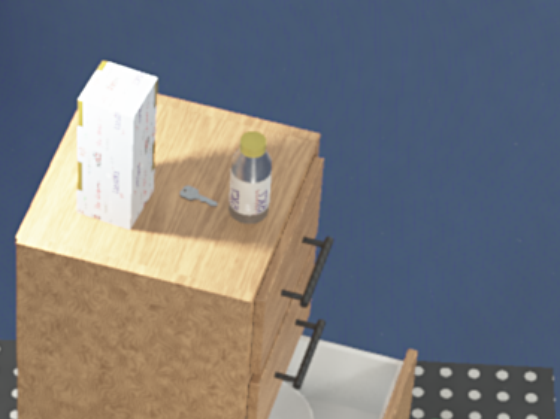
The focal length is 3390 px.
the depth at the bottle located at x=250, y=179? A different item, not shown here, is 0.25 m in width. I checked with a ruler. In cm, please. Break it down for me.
Real size ≈ 4.6 cm
Endpoints: (230, 176), (270, 178)
Size in the image = √((270 - 230)² + (178 - 176)²) = 40 px
Depth = focal length · real size / size in the image = 3390 · 4.6 / 40 = 389.8 cm
